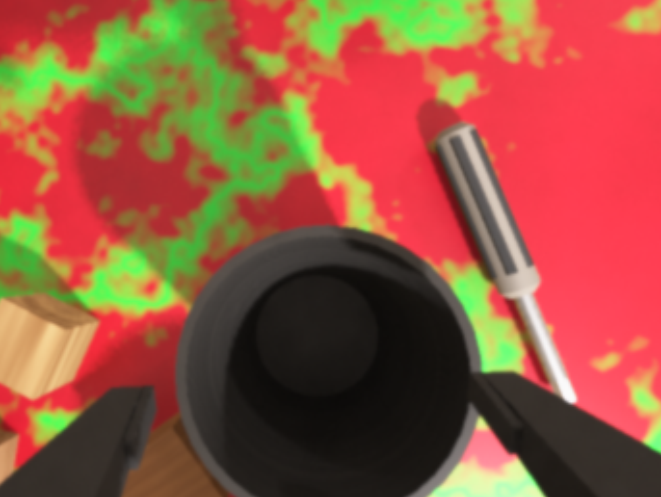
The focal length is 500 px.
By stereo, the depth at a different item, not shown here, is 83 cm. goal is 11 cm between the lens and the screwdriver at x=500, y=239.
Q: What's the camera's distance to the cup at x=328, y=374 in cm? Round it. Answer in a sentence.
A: The depth is 21 cm.
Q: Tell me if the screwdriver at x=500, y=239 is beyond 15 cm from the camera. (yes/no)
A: yes
